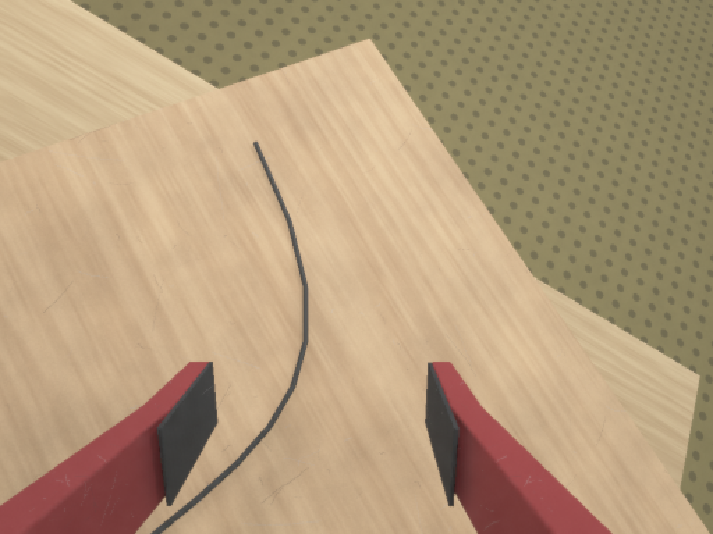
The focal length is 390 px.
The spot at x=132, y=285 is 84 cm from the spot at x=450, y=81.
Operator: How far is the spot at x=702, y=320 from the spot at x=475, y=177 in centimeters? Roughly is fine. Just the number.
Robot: 55
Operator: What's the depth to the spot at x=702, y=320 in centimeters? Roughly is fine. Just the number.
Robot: 80
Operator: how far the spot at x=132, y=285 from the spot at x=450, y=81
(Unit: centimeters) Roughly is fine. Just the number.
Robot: 84
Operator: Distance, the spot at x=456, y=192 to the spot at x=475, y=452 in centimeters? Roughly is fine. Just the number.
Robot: 17
